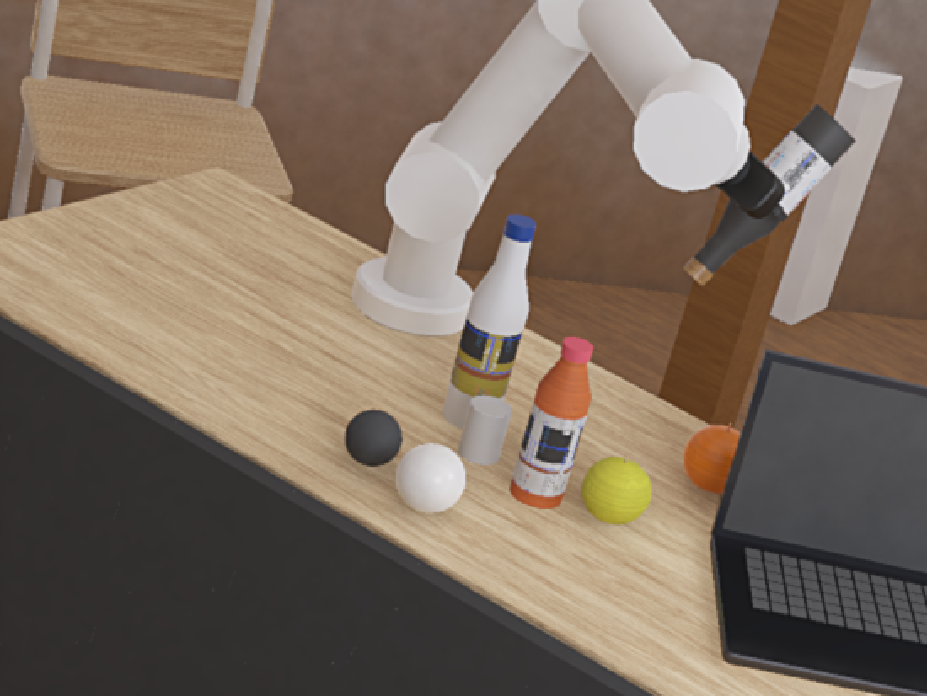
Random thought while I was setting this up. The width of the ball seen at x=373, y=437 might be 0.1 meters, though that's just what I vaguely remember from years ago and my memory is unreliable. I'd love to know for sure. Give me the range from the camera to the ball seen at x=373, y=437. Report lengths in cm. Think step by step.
True size ≈ 5.5 cm
Opposite edges: (344, 438), (401, 438)
Apparent size = 401 - 344 = 57 px
Focal length ≈ 2220 px
Depth = focal length × true size / apparent size = 2220 × 5.5 / 57 = 214.2 cm
